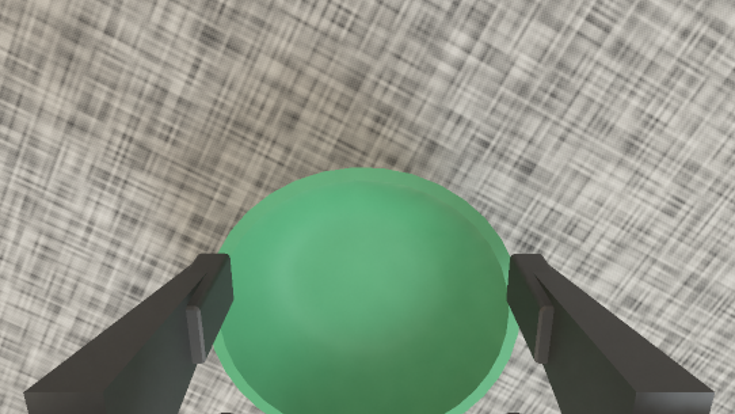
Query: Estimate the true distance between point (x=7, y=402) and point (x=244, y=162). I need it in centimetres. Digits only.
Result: 11.1
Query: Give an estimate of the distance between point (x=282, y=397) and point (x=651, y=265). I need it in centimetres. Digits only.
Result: 11
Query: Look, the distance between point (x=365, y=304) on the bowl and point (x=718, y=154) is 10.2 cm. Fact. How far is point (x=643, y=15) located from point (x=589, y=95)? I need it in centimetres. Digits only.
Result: 2.2
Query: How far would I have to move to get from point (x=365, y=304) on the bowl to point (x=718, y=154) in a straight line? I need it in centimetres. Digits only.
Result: 10.2
